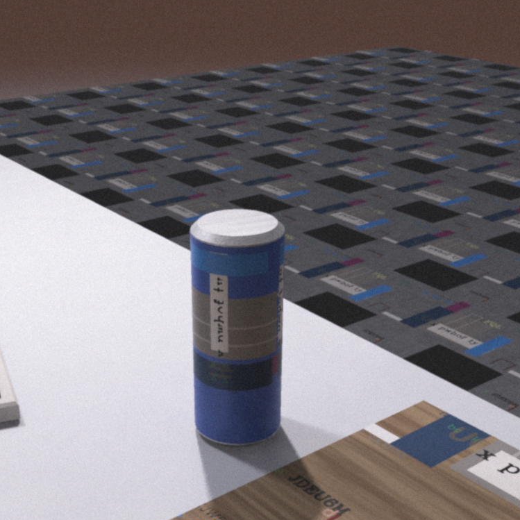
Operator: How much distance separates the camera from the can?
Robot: 51.1 centimeters
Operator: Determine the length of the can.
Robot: 13.9 centimeters
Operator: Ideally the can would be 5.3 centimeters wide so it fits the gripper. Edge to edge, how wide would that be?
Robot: 5.1 centimeters
